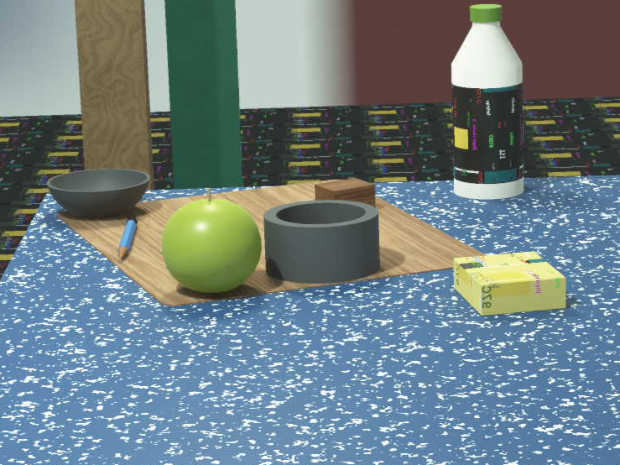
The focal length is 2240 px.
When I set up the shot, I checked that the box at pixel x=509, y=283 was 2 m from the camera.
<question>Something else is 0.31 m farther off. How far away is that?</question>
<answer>2.31 m</answer>
